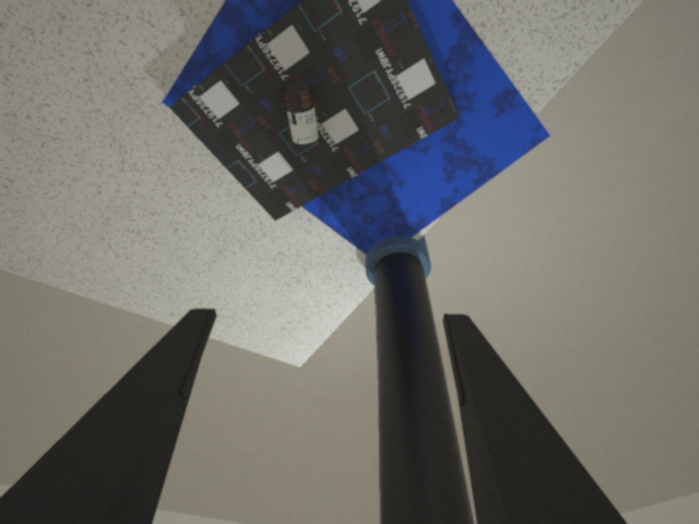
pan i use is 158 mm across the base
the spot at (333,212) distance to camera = 487 mm
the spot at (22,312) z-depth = 1793 mm
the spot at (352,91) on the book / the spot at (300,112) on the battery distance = 56 mm
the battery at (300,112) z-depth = 361 mm
